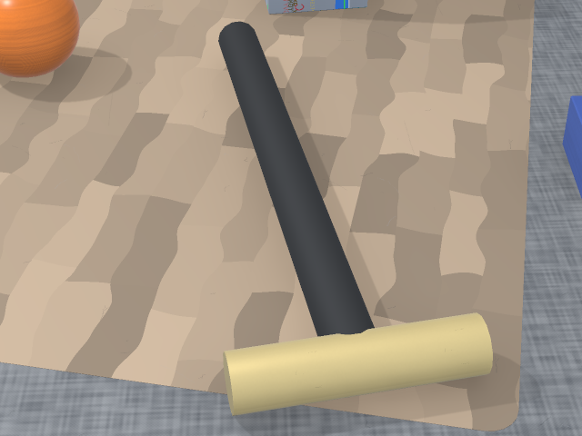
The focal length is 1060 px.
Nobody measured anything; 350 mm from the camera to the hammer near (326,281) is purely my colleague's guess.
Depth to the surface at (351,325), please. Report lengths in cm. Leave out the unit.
44.9
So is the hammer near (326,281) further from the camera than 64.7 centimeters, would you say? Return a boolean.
False
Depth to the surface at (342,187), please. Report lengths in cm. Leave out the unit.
57.4
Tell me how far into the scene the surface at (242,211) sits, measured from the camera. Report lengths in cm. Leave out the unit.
55.7
